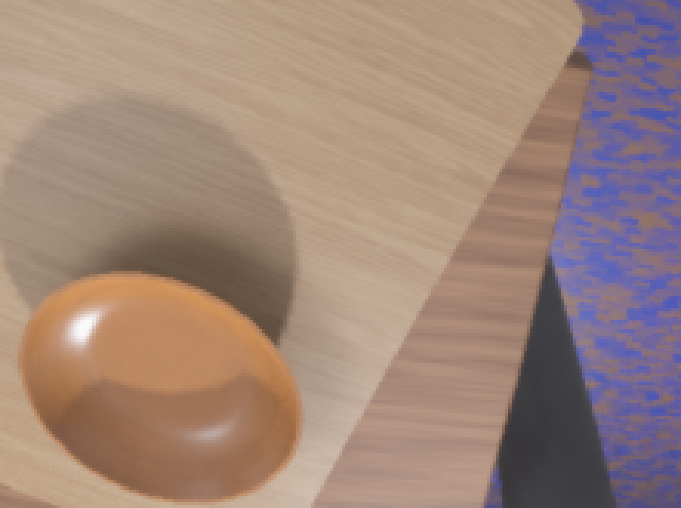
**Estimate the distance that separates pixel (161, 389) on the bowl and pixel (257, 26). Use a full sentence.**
The vector from pixel (161, 389) on the bowl to pixel (257, 26) has a length of 21.8 cm.

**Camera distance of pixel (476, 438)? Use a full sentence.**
The camera sees pixel (476, 438) at a depth of 42.4 cm.

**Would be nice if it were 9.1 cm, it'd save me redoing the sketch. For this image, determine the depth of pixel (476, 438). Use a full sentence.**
The range from the camera to pixel (476, 438) is 42.4 cm.

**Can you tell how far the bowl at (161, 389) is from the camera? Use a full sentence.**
The bowl at (161, 389) is at a depth of 41.9 cm.

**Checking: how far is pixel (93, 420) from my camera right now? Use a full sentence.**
Along the camera's viewing axis, pixel (93, 420) is 42.3 cm out.

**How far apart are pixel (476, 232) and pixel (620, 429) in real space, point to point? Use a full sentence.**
The distance from pixel (476, 232) to pixel (620, 429) is 120 cm.

